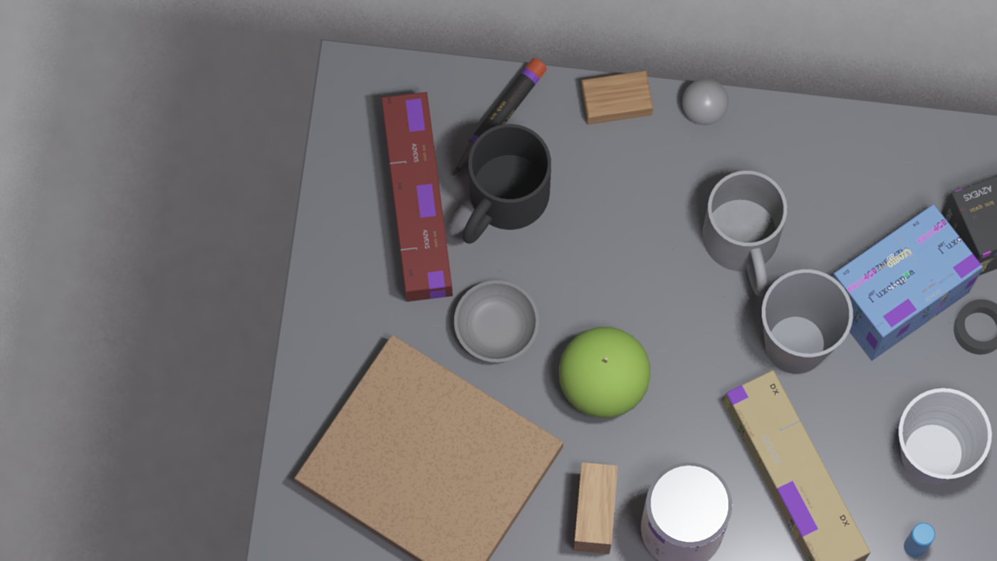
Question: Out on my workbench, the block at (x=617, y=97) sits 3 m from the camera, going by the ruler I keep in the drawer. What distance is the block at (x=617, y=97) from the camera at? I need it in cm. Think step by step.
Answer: Depth = 300.0 cm (your figure)
No estimate is needed, so the answer is 300.0 cm.
